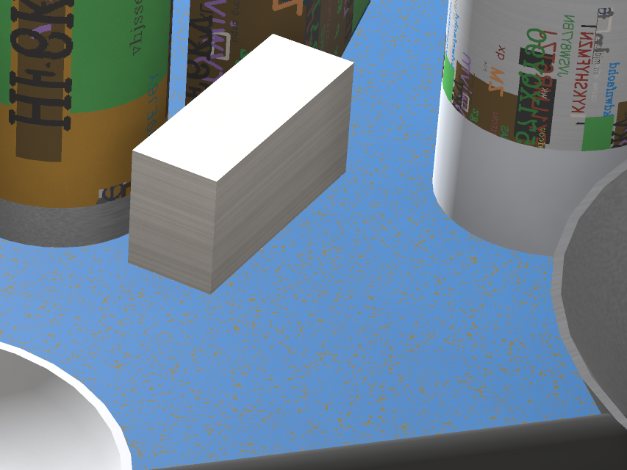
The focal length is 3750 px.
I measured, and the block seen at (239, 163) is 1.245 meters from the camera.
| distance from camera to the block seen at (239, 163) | 1.245 meters |
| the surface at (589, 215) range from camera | 1.228 meters |
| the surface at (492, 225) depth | 1.291 meters |
